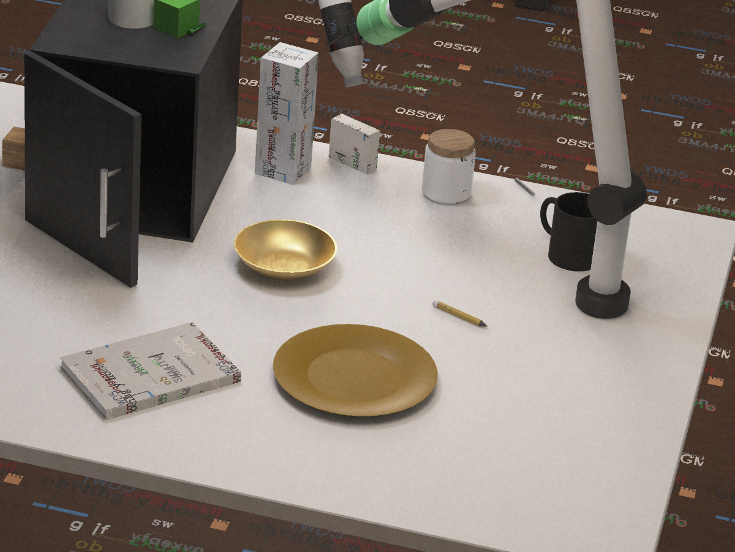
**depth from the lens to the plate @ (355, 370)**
about 3.39m

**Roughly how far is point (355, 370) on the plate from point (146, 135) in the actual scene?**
about 0.75m

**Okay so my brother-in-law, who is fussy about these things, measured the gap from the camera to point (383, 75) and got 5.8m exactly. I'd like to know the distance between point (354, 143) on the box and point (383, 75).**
about 1.96m

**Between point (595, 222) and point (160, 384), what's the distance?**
about 0.76m

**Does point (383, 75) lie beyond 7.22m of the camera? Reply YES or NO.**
NO

